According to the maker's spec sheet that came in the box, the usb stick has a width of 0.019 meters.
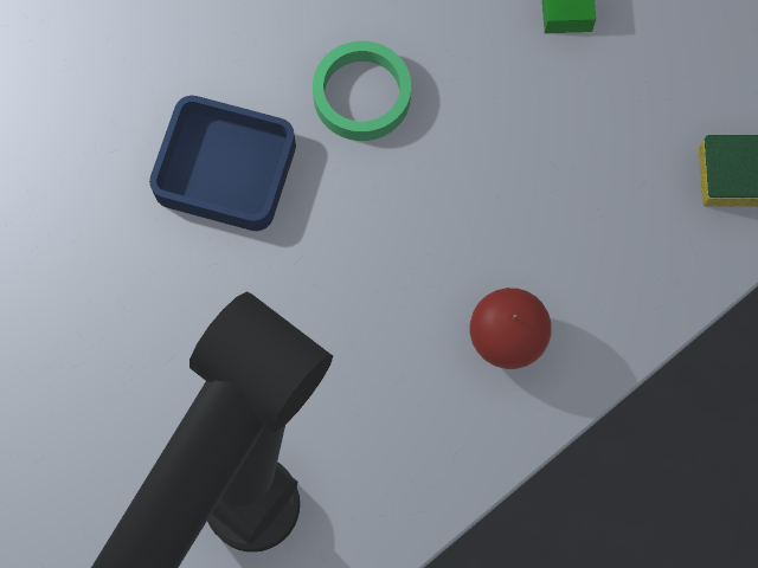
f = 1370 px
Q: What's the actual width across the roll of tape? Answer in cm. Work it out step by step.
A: Distance from the camera ~ 135.3 cm
Edges: (313, 91), (410, 91)
Size in pixels = 410 - 313 = 97 px
Actual size = distance from the camera * size in pixels / focal length = 135.3 * 97 / 1370 = 9.6 cm
